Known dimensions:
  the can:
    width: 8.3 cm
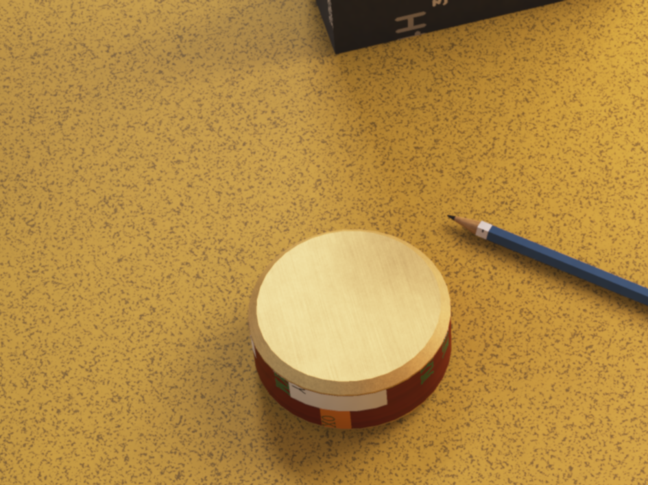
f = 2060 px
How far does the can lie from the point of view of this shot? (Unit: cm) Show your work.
Real size = 8.3 cm (as stated)
Opposite edges: (250, 332), (450, 327)
Size in pixels = √((450 − 250)² + (332 − 327)²) = 200 px
Depth = focal length × real size / size in pixels = 2060 × 8.3 / 200 = 85.5 cm
